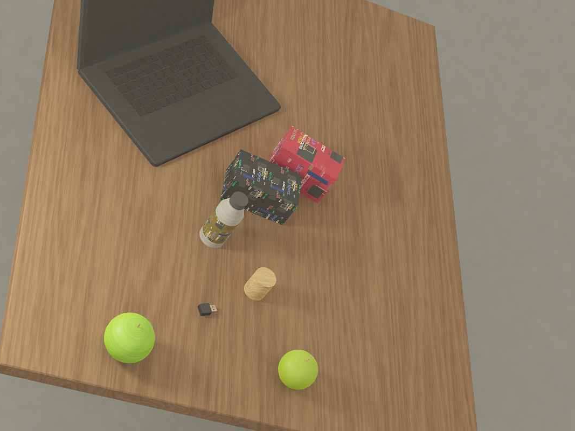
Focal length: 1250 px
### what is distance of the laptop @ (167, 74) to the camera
I'd say 7.8 ft.

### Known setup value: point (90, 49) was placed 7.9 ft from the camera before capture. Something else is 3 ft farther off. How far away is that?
Going by the figure you gave, it's 10.9 ft.

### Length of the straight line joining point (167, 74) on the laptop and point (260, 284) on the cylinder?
It comes to 1.7 ft.

